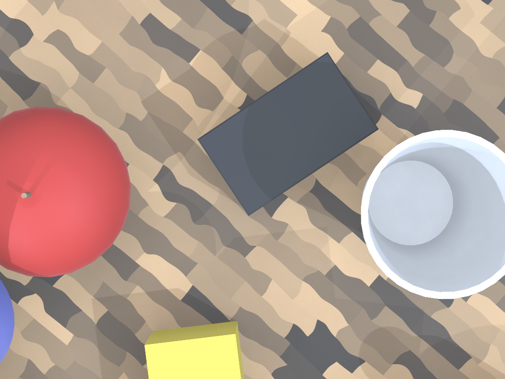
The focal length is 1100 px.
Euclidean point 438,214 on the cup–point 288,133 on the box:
3.9 in
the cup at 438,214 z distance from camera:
22.8 in
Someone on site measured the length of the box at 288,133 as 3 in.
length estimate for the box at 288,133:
3 in
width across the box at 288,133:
1.8 in
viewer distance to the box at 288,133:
21.1 in
